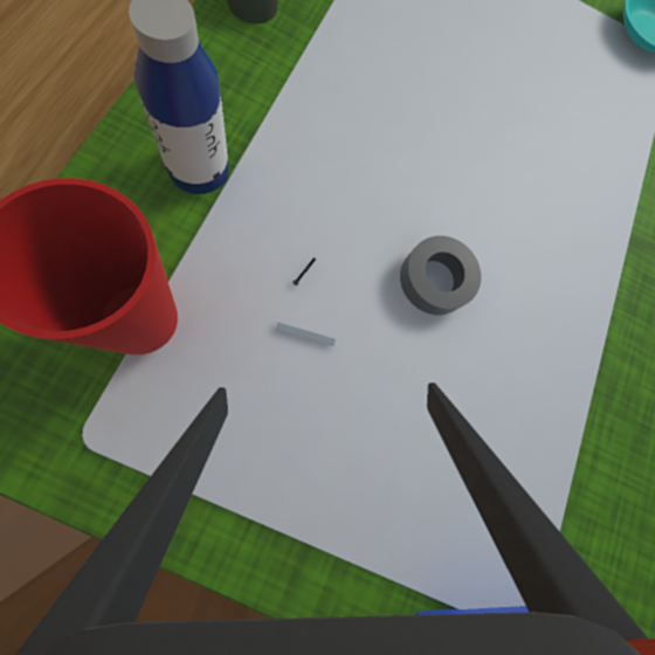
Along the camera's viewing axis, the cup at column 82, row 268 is 9.2 inches out.
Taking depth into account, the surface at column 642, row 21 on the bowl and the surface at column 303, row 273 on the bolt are 18.4 inches apart.
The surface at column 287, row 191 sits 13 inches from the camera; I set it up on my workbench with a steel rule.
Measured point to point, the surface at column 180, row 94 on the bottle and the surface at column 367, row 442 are 9.9 inches apart.
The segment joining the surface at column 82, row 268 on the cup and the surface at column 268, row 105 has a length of 8.3 inches.
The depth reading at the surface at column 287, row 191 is 13 inches.
